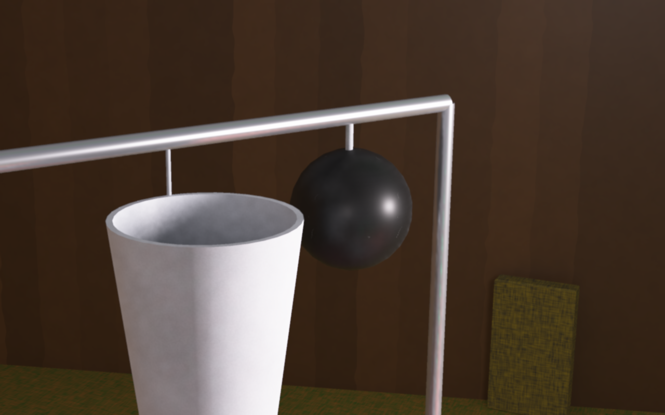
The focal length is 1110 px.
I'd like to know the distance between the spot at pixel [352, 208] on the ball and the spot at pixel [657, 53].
Around 254.7 centimetres

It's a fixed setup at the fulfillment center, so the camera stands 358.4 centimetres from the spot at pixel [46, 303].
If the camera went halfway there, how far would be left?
179.2 centimetres

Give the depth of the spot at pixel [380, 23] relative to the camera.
Around 319.6 centimetres

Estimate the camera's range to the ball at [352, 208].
Around 60.5 centimetres

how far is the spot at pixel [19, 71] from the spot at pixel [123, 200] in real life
Around 50.2 centimetres

